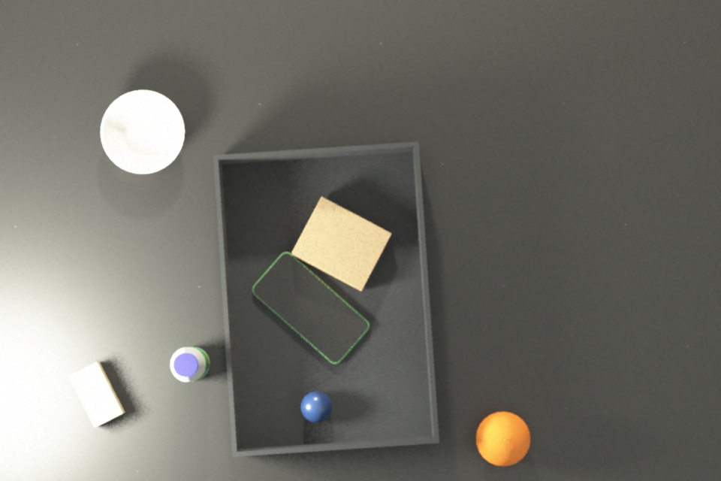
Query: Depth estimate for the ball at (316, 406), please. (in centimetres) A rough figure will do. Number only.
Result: 272
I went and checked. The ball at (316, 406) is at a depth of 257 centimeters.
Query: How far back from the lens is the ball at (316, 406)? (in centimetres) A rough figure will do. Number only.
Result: 257
